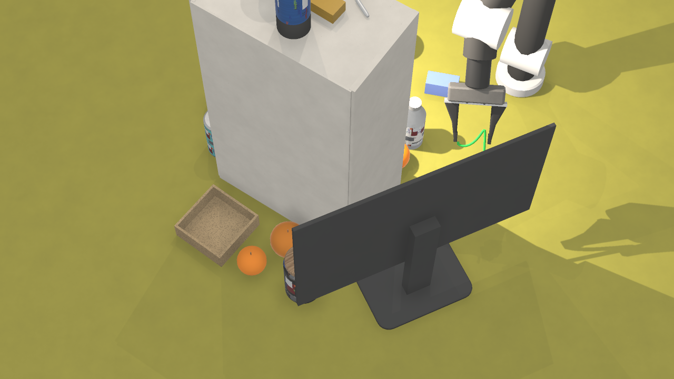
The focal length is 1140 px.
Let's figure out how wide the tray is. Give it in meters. about 0.14 m
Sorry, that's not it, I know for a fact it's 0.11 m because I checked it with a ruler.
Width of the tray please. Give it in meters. 0.11 m
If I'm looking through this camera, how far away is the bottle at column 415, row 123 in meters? about 1.95 m
